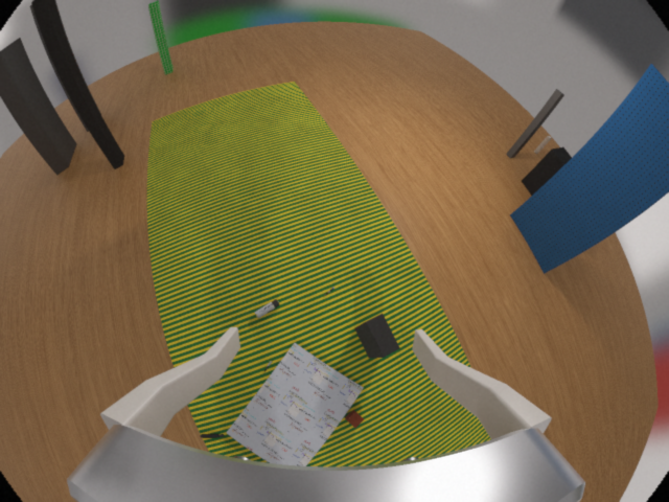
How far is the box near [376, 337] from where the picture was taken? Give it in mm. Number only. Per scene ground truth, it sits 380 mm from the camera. 380
